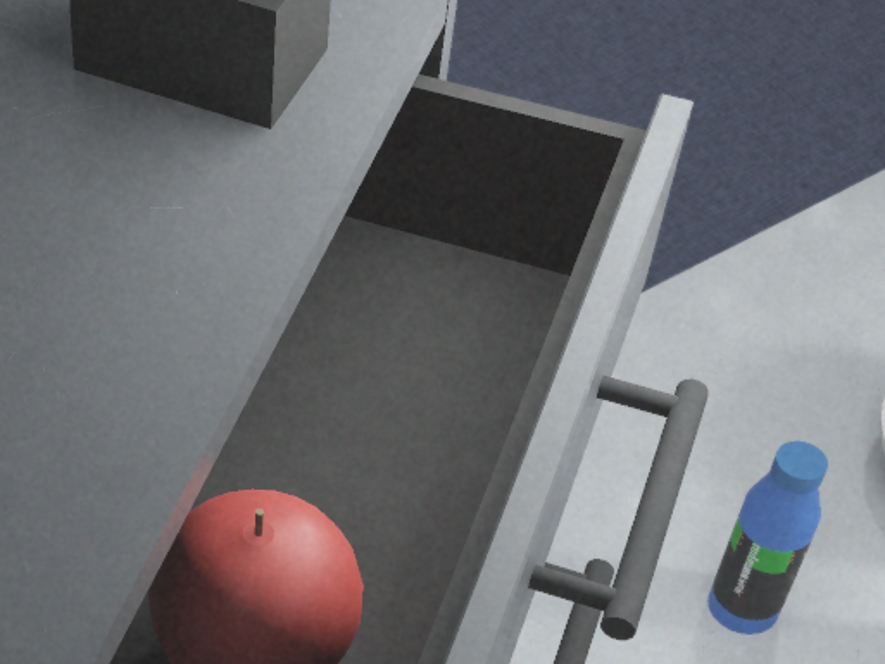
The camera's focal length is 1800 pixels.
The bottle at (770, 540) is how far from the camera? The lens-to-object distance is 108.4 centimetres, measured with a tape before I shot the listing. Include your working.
Distance from the camera ≈ 108.4 cm (your figure)
Answer: 108.4 cm
